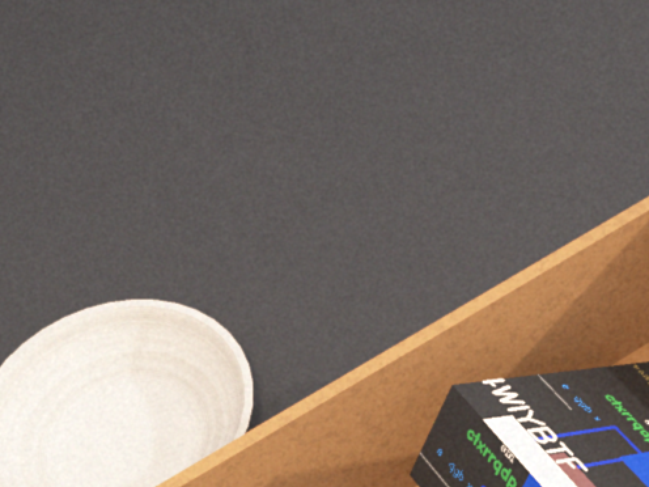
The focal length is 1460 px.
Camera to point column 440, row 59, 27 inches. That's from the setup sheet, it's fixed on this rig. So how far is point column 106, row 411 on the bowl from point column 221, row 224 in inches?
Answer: 4.2 inches.
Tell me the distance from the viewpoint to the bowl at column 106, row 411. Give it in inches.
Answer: 22.5 inches.
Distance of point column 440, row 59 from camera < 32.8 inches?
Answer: Yes.
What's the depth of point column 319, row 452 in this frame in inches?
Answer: 19 inches.
